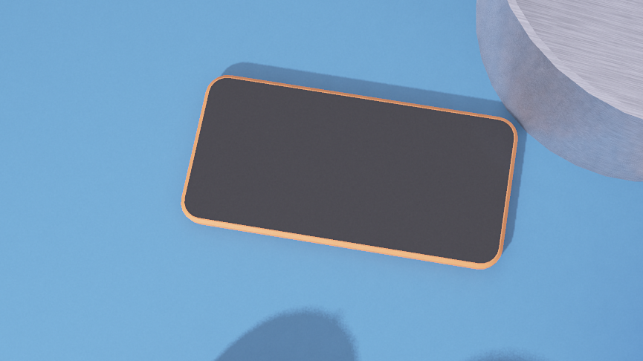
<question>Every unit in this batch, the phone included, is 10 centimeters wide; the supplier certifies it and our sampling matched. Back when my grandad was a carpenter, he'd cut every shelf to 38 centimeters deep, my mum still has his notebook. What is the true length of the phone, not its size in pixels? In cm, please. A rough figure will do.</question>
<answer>approx. 21 centimeters</answer>
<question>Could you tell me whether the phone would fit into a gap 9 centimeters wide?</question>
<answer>no</answer>
